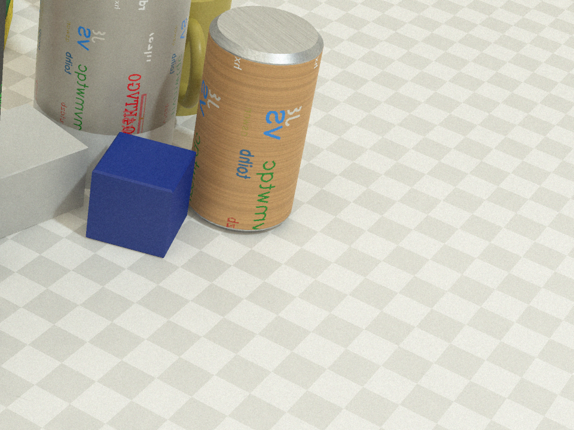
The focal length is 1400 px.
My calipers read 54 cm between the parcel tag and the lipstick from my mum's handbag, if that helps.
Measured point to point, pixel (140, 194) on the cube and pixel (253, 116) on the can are 7.7 cm apart.
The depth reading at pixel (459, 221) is 89 cm.
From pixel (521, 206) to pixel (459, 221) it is 5.3 cm.
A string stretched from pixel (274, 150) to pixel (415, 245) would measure 11.6 cm.
